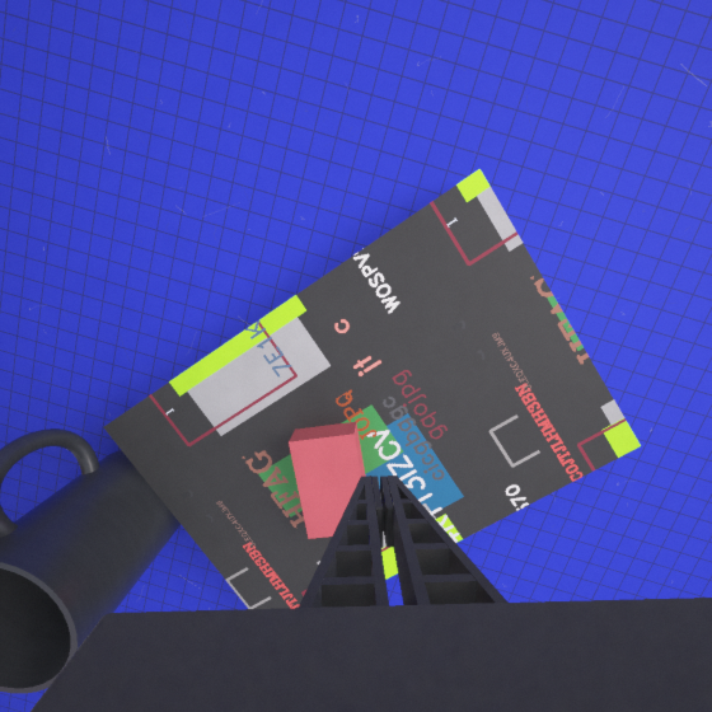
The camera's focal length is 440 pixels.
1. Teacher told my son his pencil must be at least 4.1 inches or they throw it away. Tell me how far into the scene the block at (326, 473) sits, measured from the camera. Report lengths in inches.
9.1 inches
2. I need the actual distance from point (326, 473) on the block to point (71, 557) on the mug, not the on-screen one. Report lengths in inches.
4.8 inches
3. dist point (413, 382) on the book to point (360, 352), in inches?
1.3 inches
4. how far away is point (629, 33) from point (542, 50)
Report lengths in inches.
1.7 inches
